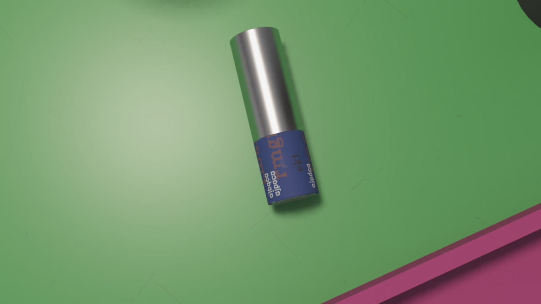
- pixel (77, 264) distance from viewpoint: 27.8 centimetres.
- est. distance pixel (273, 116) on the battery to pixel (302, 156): 1.9 centimetres.
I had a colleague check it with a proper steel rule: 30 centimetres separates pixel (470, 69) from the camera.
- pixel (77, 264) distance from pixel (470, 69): 19 centimetres.
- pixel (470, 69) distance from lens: 30 centimetres.
